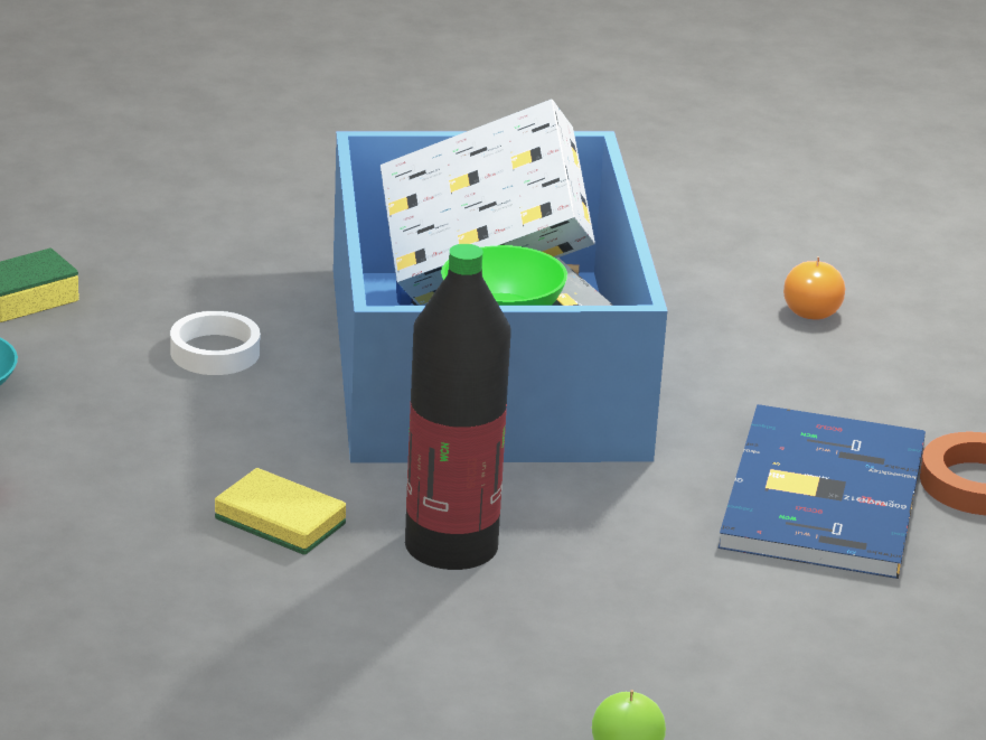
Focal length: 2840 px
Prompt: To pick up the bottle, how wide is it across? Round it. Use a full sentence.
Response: The bottle has a width of 9 centimetres.

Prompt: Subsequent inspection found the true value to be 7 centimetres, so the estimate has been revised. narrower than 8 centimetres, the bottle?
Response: yes

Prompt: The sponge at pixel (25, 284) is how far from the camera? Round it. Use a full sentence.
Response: The camera is separated from the sponge at pixel (25, 284) by 247 centimetres.

